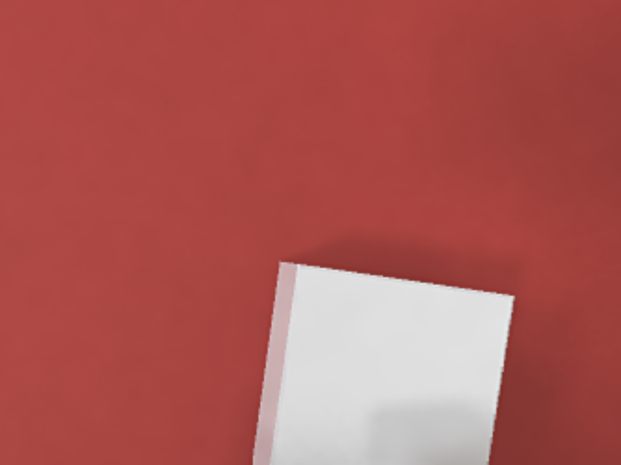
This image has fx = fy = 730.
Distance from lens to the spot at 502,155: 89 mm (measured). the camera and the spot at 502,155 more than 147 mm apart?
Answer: no
